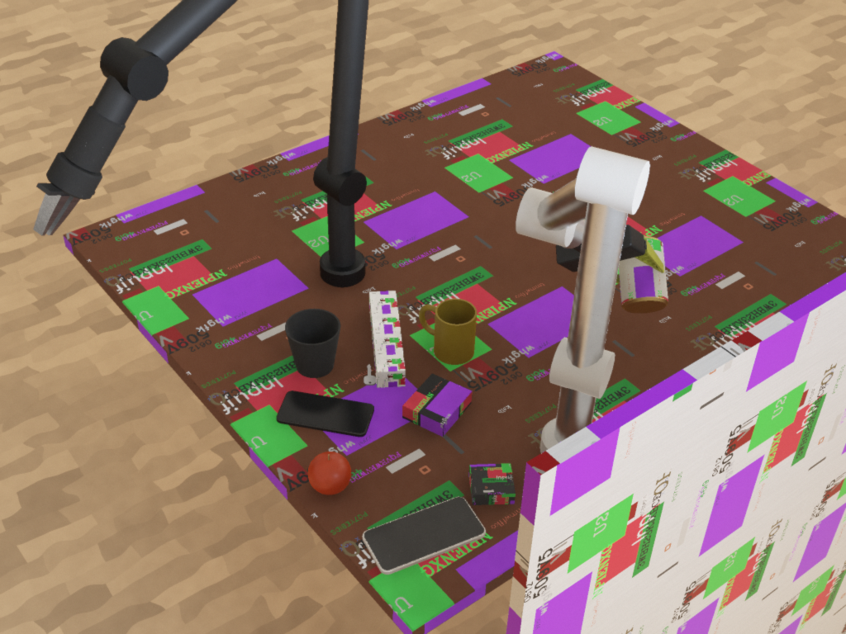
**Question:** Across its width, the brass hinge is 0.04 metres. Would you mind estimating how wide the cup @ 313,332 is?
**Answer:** 0.07 metres.

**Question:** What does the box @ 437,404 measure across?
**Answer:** 0.08 metres.

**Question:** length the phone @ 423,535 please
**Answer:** 0.16 metres.

